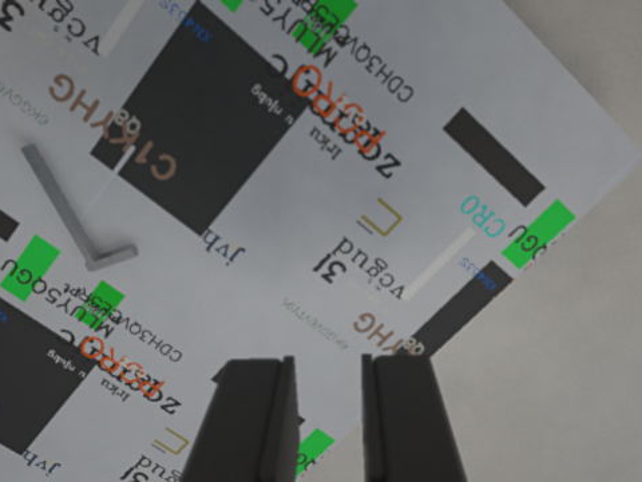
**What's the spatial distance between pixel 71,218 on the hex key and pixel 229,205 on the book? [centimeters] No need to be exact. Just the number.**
4

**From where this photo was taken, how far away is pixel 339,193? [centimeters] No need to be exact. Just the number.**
13

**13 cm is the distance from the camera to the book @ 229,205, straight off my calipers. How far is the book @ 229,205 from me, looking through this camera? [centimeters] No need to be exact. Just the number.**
13

